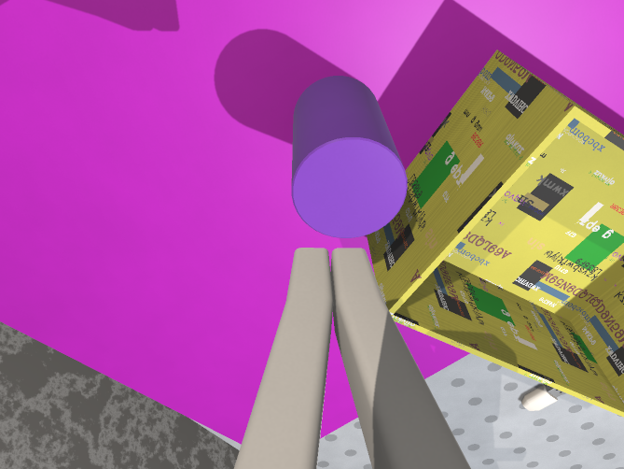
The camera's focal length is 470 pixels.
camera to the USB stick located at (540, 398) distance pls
0.369 m
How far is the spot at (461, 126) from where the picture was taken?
0.225 m
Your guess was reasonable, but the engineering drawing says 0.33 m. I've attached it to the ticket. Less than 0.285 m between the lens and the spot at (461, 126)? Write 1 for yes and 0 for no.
0
